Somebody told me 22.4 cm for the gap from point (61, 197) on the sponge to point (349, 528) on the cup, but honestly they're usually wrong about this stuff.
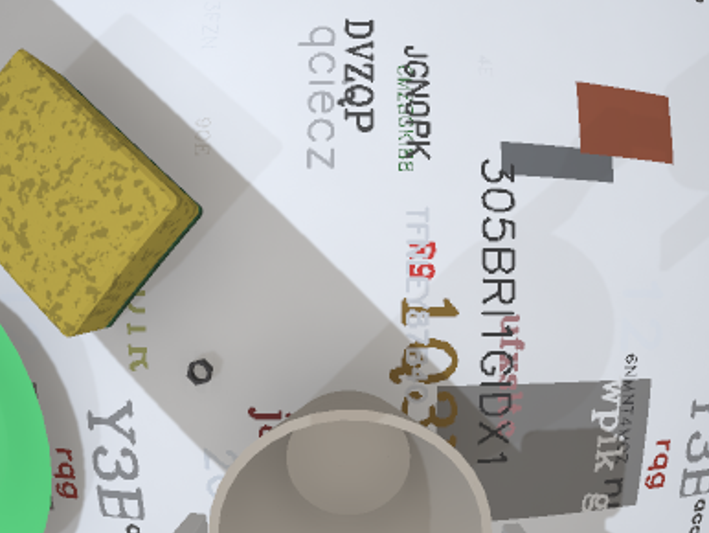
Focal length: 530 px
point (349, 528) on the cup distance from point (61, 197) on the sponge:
17.5 cm.
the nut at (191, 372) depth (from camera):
21.4 cm.
